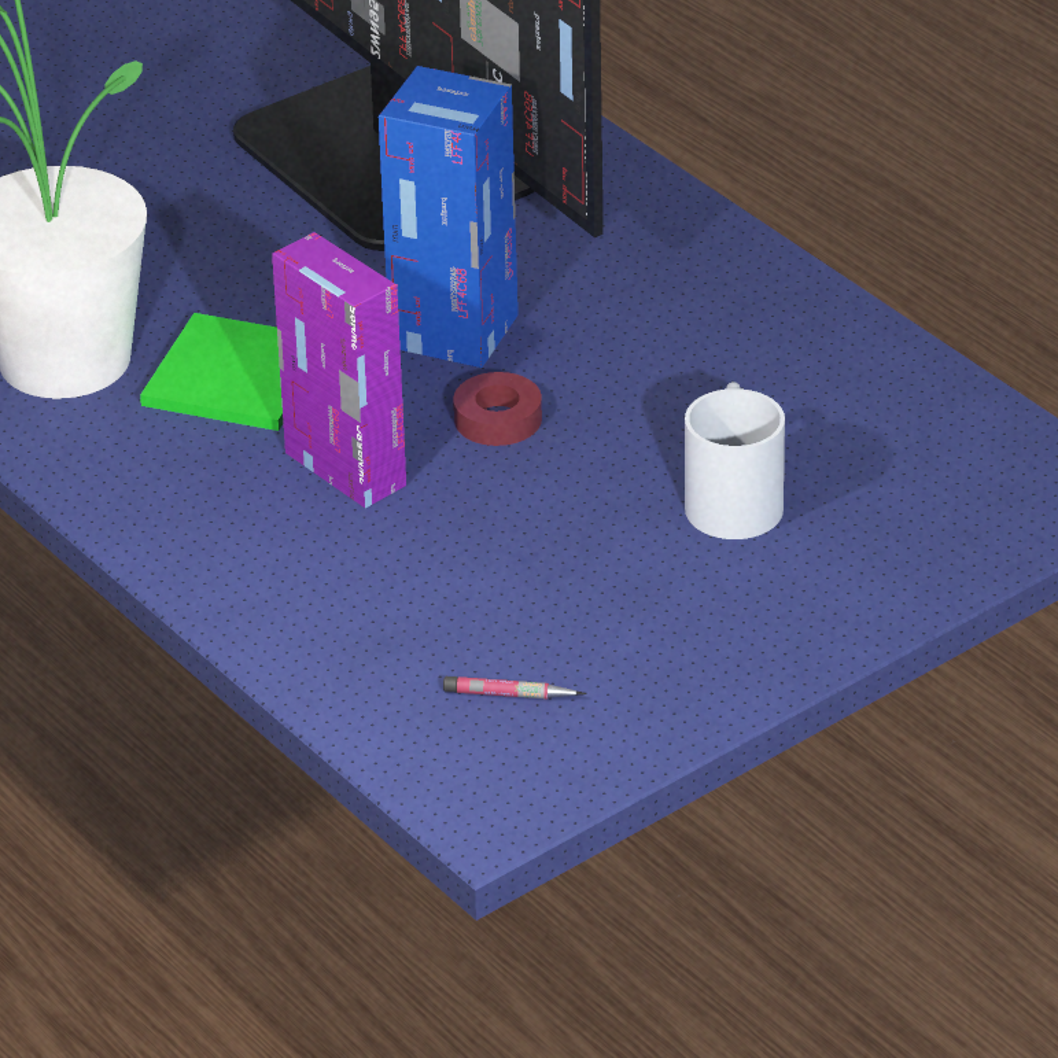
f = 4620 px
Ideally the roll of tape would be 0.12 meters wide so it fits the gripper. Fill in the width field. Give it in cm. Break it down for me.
Distance from the camera ≈ 331.8 cm
Edge pixels: (454, 408), (541, 408)
Span in the image = 541 − 454 = 87 px
Physical span = distance from the camera × span in the image / focal length = 331.8 × 87 / 4620 = 6.2 cm
